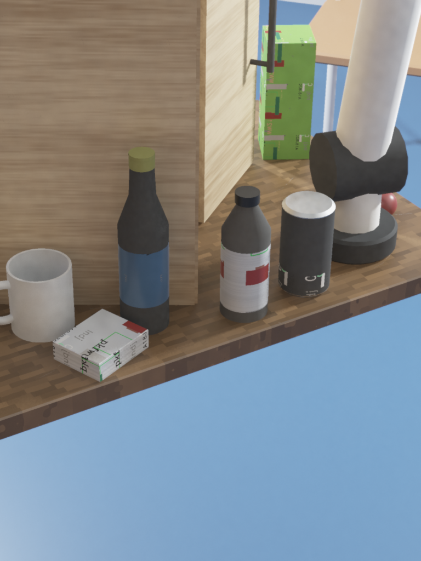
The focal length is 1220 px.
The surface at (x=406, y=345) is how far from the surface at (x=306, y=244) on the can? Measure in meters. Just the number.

1.33

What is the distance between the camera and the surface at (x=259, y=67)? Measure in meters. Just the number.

4.13

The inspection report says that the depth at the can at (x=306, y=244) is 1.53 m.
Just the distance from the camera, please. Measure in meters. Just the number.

1.53

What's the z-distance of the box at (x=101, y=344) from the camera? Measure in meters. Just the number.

1.44

